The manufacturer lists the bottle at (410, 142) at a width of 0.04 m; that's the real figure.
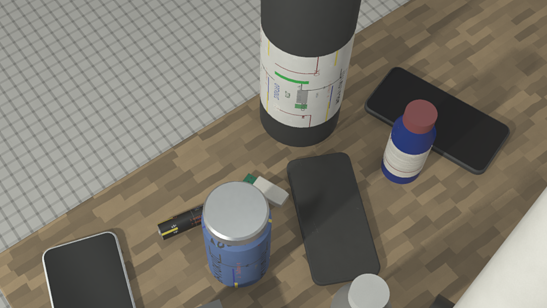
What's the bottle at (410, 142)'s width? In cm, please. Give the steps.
Physical span ≈ 4.0 cm (as stated)
No estimate is needed, so the answer is 4.0 cm.
